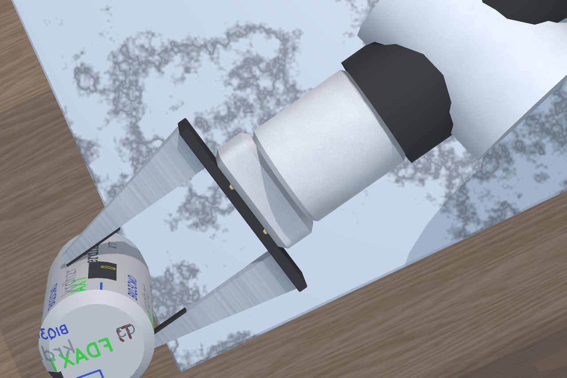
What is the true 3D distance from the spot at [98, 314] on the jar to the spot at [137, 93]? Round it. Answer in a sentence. The direct distance between the spot at [98, 314] on the jar and the spot at [137, 93] works out to 46 cm.
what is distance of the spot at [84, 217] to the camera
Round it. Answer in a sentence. The range from the camera to the spot at [84, 217] is 172 cm.
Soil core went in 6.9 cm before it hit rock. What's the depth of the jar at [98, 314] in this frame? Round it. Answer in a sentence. The jar at [98, 314] sits 68 cm from the camera.
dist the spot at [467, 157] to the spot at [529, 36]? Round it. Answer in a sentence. The distance from the spot at [467, 157] to the spot at [529, 36] is 42 cm.
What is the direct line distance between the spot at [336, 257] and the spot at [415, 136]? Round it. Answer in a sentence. The direct distance between the spot at [336, 257] and the spot at [415, 136] works out to 40 cm.
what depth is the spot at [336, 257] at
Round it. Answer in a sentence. The spot at [336, 257] has a depth from the camera of 109 cm.
